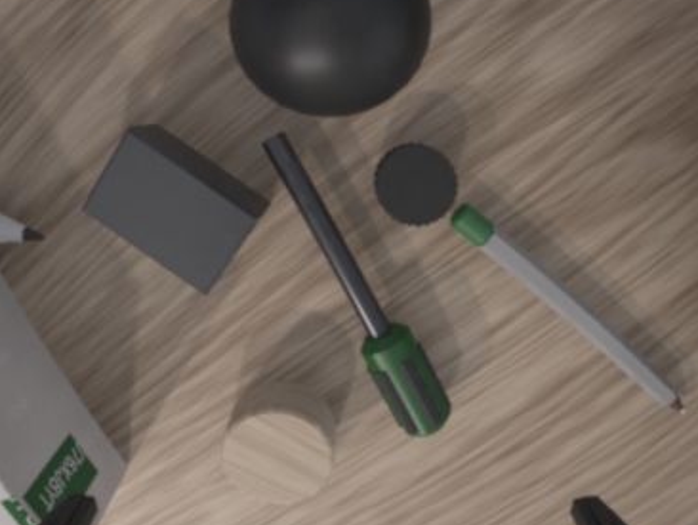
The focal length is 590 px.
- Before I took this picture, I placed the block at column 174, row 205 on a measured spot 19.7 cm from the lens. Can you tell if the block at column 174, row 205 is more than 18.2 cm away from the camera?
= yep
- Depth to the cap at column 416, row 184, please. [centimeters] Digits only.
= 21.5
